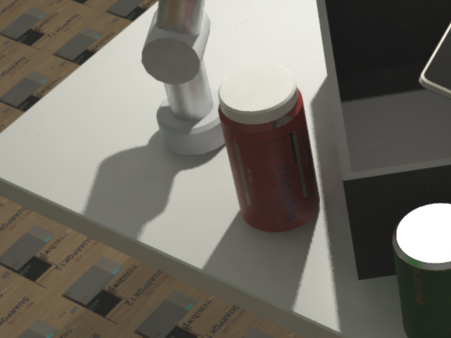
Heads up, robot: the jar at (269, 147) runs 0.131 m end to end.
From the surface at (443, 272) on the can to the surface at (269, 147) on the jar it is 0.177 m.
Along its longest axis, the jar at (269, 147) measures 0.131 m.
